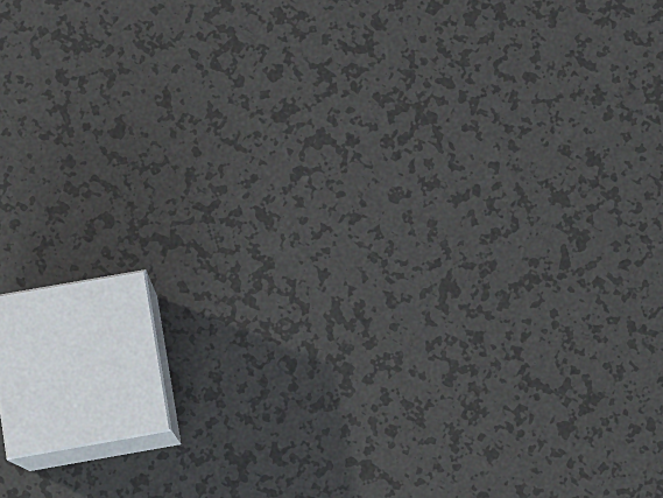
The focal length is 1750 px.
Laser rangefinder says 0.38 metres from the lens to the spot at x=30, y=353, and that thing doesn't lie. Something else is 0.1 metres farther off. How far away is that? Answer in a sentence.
It works out to 0.48 metres.
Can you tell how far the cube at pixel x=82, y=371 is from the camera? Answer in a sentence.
It's 0.38 metres away.
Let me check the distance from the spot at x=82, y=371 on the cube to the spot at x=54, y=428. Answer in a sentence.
It comes to 0.014 metres.
